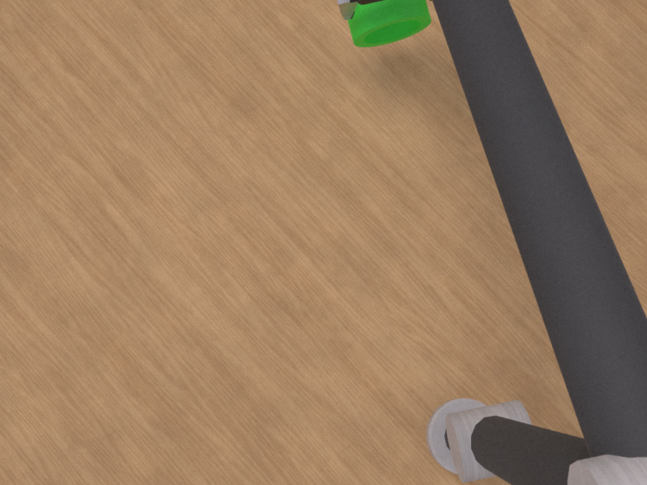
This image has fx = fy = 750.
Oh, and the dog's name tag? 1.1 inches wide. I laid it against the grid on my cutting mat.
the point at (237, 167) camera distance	43.7 inches
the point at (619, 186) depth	43.1 inches
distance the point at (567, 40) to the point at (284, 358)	25.6 inches
